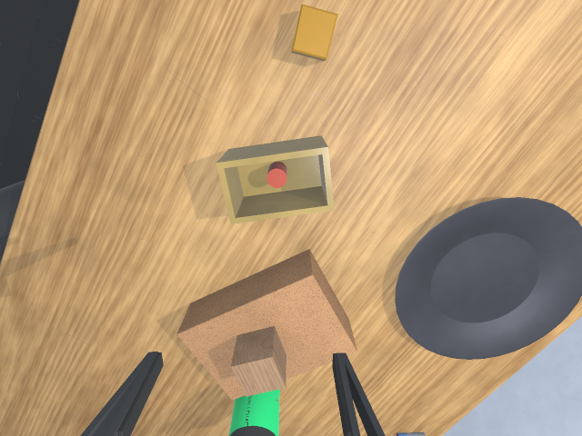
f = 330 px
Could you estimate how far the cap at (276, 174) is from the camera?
About 329 mm

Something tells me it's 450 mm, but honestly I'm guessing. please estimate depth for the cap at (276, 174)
About 329 mm

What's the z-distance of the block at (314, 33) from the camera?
About 286 mm

